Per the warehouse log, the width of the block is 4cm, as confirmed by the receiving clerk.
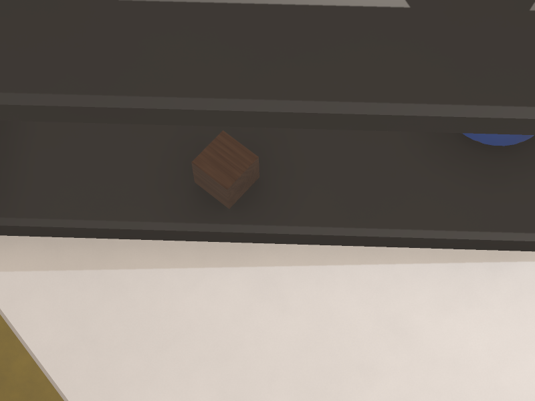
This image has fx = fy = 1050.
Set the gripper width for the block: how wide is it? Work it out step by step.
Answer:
Real span ≈ 4.0 cm, as given
There's nothing to calculate: the width is 4.0 cm.
